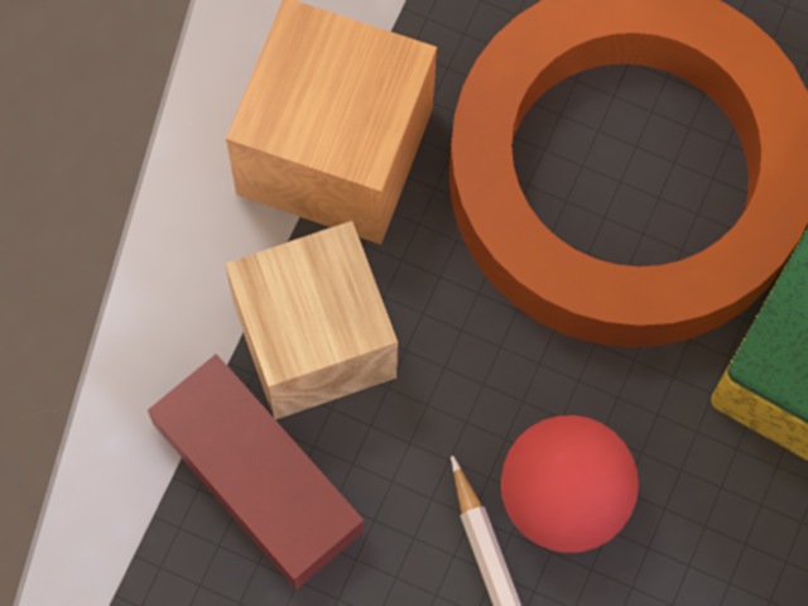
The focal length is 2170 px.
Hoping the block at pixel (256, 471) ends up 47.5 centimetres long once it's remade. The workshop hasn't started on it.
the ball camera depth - 61.1 centimetres
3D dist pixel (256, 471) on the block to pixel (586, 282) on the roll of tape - 11.3 centimetres
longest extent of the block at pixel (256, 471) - 6.8 centimetres
